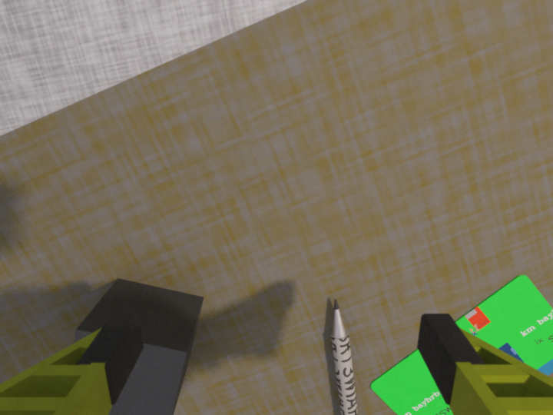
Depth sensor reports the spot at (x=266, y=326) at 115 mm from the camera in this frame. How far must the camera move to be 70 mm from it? 45 mm
